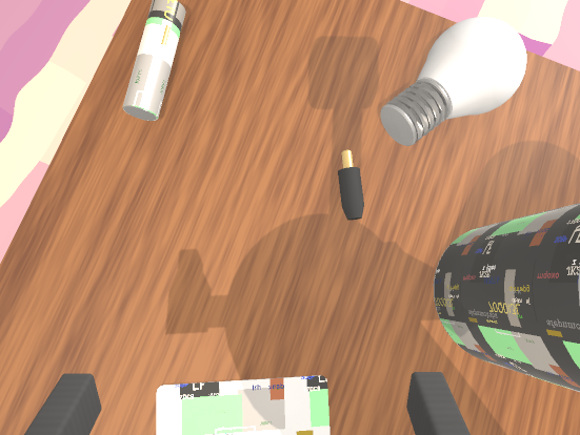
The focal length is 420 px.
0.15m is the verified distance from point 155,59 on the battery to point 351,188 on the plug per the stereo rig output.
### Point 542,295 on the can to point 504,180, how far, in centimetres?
Approximately 14.7cm.

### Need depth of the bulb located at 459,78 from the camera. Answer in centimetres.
Approximately 25.1cm.

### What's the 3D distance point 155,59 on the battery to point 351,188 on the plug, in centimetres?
15cm.

